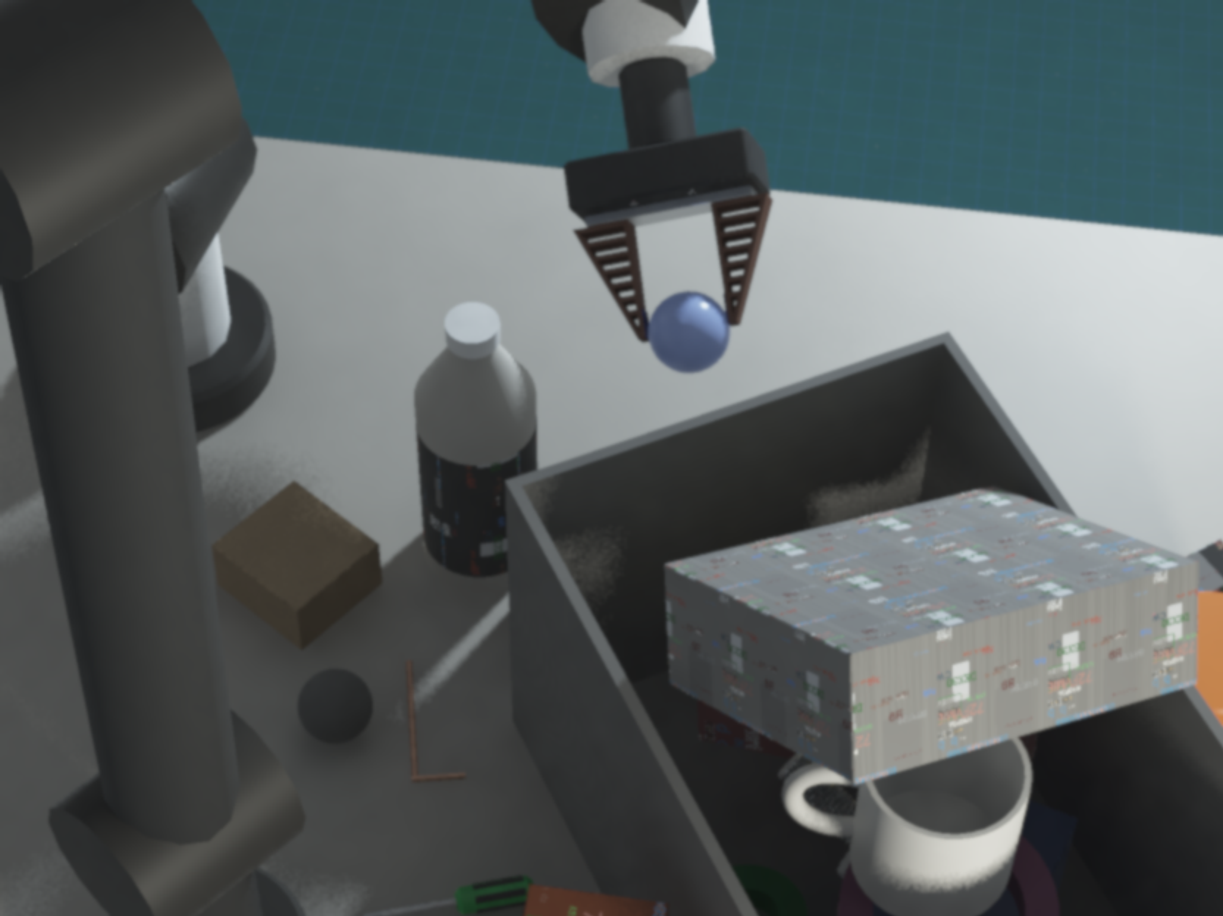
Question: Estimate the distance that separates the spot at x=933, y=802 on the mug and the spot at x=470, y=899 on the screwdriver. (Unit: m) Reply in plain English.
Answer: Close to 0.28 m.

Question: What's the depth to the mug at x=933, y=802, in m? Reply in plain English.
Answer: 1.41 m, roughly.

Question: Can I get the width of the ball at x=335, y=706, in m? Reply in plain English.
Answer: Looks like 0.04 m.

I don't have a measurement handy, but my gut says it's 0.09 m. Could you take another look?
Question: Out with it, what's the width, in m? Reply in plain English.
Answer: Probably around 0.04 m.

